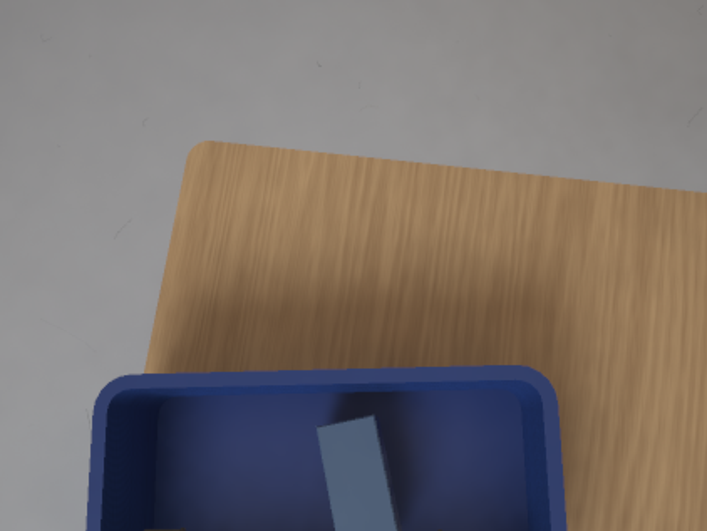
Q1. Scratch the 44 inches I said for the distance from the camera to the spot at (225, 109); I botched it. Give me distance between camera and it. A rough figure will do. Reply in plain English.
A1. About 17 inches from the camera.

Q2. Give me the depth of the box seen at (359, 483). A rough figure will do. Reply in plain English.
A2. I'd estimate 13 inches.

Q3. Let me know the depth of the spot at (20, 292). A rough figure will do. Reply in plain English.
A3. It's 16 inches away.

